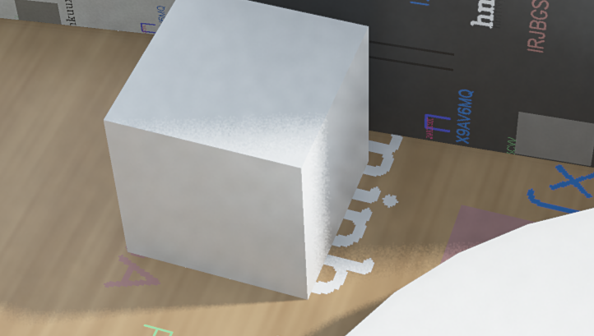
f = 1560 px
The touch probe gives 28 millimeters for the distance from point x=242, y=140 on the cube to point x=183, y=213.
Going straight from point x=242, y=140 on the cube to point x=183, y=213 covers 28 millimeters.
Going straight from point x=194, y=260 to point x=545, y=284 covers 78 millimeters.
